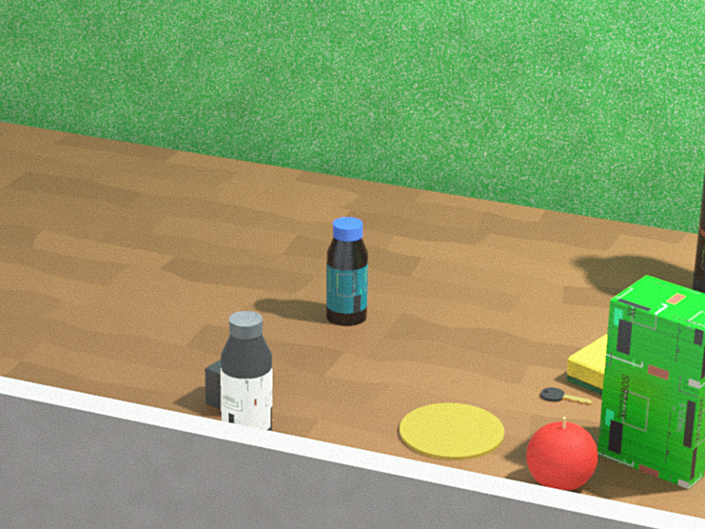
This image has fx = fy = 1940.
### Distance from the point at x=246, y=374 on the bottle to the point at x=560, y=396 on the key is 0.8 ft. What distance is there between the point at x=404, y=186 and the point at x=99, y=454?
Straight line: 2.7 ft.

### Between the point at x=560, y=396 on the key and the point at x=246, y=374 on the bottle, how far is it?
You said it's 0.8 ft.

